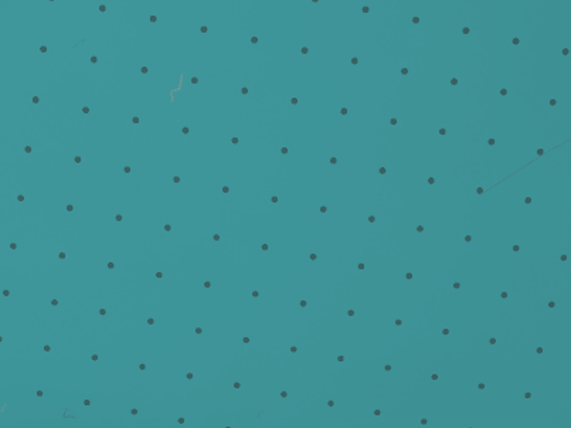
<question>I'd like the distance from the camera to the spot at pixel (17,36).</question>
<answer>Roughly 21.3 centimetres.</answer>
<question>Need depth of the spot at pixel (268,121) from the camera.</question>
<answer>Roughly 21.6 centimetres.</answer>
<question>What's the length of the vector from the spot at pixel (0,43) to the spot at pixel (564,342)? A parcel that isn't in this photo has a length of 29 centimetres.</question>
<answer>Roughly 12.9 centimetres.</answer>
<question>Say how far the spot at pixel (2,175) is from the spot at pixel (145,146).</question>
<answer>Roughly 3 centimetres.</answer>
